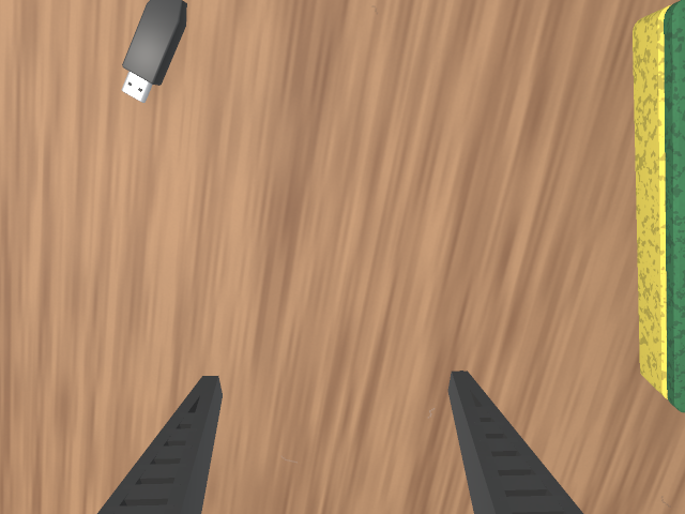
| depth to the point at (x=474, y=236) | 16.4 centimetres. |
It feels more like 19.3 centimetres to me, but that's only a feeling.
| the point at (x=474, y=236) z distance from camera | 16.4 centimetres. |
